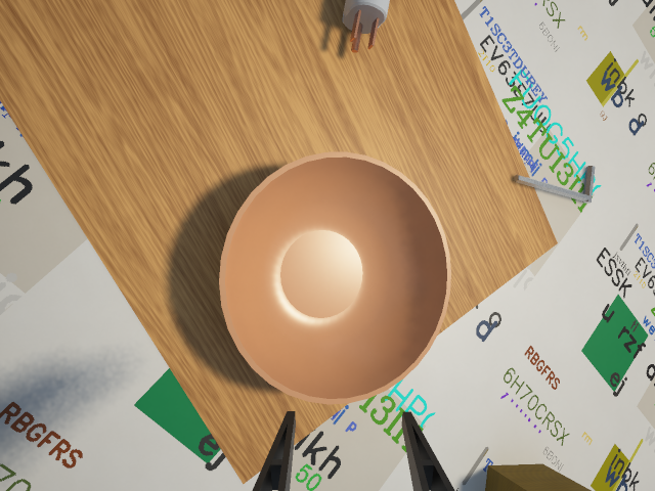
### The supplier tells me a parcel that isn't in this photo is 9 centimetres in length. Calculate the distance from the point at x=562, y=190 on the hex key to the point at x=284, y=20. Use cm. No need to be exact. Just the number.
25

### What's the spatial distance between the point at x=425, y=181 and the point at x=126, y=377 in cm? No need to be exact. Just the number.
23

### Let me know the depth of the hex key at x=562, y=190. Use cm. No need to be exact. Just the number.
36

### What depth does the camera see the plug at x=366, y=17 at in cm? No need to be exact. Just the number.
28

